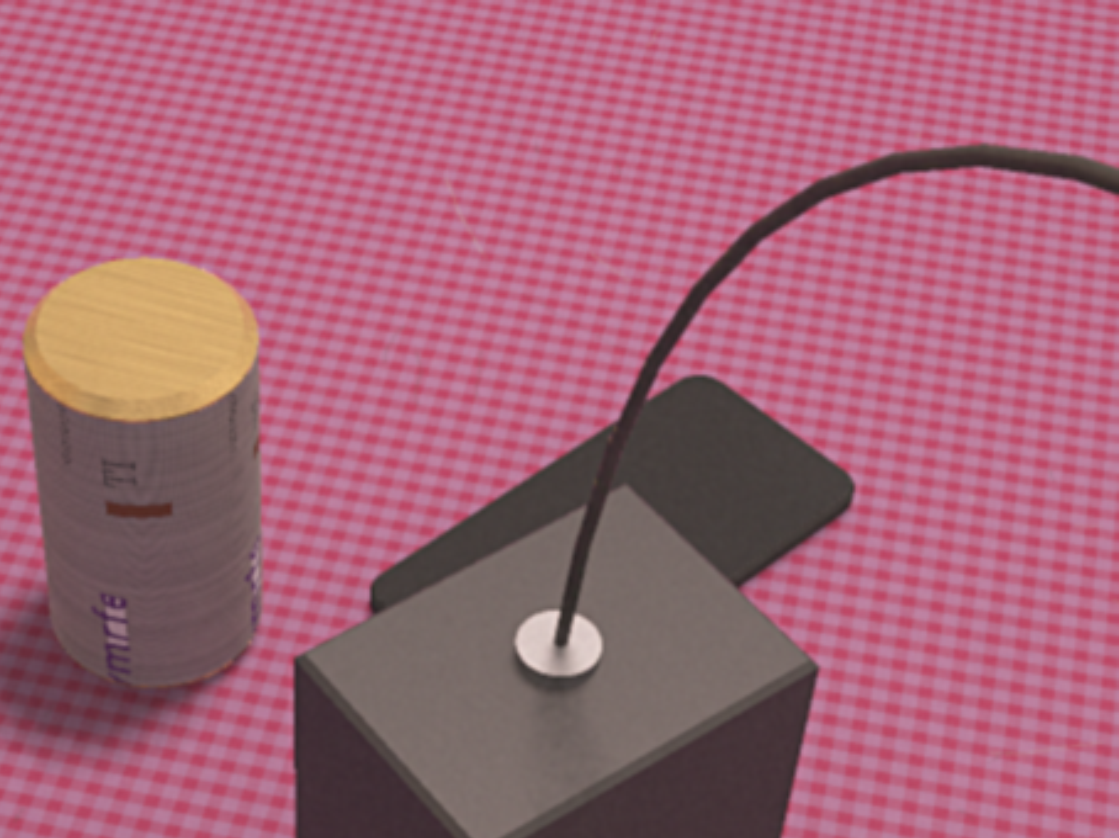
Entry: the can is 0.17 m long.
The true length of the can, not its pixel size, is 0.17 m.
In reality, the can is 0.08 m wide.
